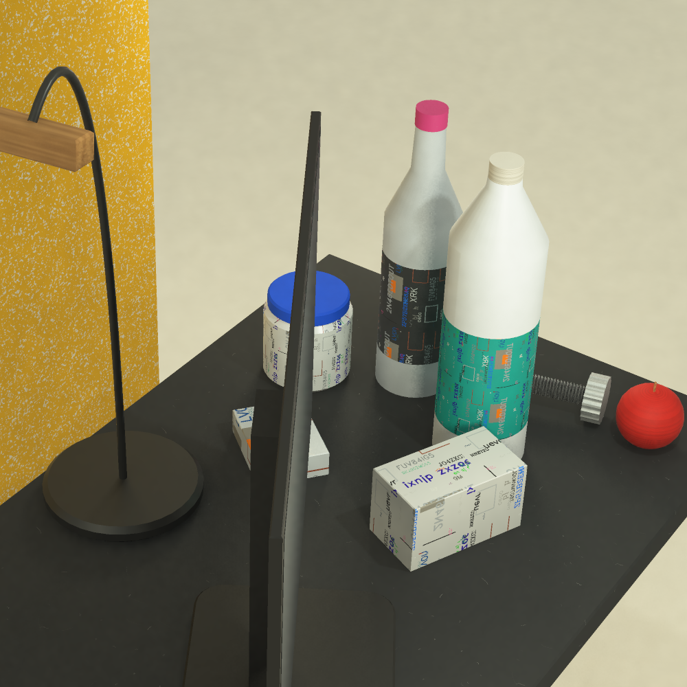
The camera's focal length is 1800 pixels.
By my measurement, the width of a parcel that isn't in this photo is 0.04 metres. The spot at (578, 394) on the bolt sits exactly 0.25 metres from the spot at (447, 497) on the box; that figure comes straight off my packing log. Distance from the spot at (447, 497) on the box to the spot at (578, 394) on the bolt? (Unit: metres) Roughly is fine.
0.25 metres
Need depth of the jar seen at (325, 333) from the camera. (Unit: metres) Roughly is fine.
1.7 metres
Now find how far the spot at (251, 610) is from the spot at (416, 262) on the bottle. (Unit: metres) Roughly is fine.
0.44 metres
